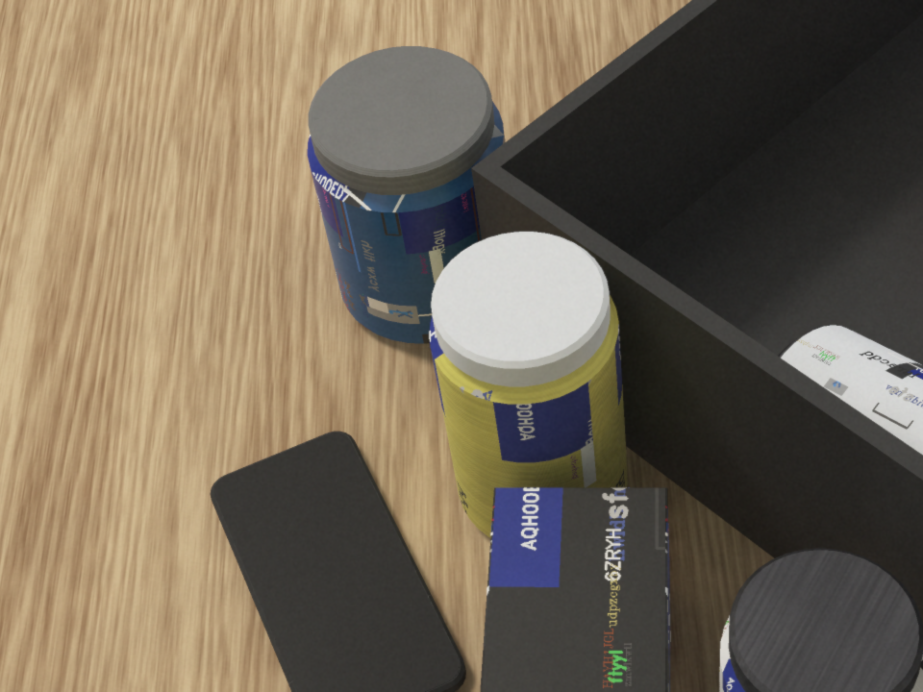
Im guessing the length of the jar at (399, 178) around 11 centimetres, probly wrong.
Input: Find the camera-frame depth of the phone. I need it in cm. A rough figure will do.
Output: Close to 75 centimetres.
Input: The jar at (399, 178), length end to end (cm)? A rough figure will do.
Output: Approximately 13 centimetres.
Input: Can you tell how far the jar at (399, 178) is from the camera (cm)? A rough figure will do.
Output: The jar at (399, 178) sits about 75 centimetres away.
